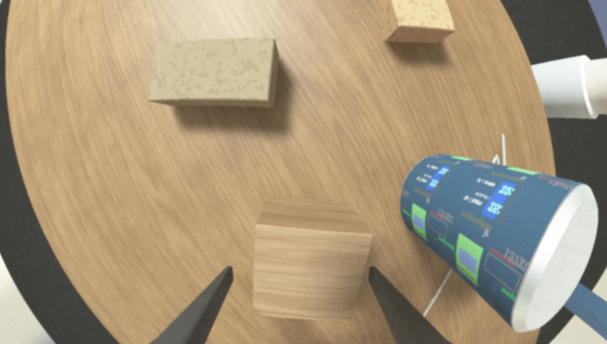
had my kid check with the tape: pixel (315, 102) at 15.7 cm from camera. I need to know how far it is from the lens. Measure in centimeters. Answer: 15.7 centimeters.
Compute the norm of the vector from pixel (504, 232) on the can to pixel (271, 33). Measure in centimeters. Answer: 17.6 centimeters.
